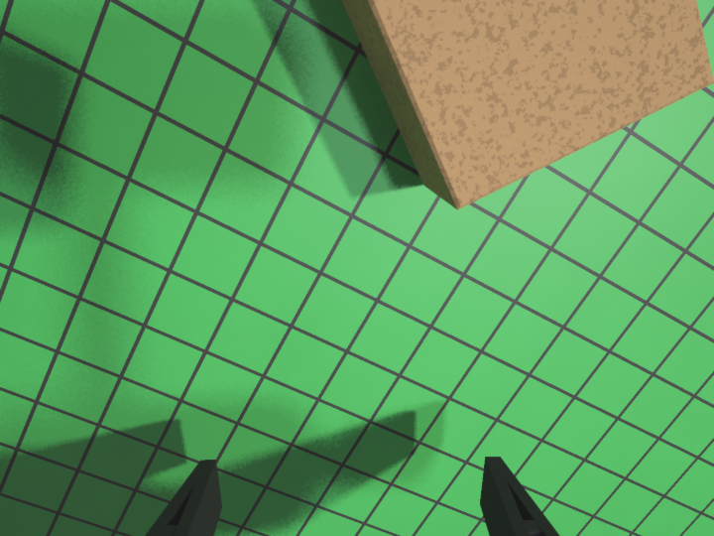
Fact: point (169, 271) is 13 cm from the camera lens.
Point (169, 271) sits 13 cm from the camera.
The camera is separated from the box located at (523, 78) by 8.9 cm.
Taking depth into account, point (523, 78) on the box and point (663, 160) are 6.8 cm apart.
